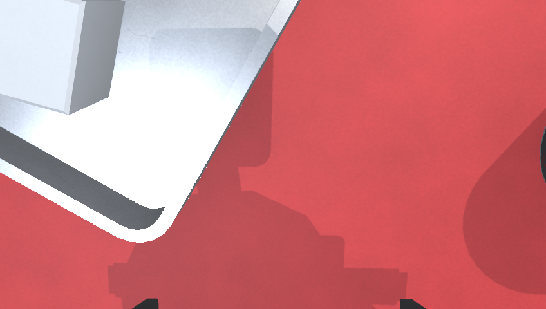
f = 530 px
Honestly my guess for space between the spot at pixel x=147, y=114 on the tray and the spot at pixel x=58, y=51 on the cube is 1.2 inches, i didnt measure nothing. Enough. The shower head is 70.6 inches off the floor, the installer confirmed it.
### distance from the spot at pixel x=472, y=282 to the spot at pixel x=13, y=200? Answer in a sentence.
A string stretched from the spot at pixel x=472, y=282 to the spot at pixel x=13, y=200 would measure 6.6 inches.

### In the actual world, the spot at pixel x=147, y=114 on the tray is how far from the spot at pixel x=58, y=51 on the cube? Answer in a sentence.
The spot at pixel x=147, y=114 on the tray and the spot at pixel x=58, y=51 on the cube are 1.6 inches apart.

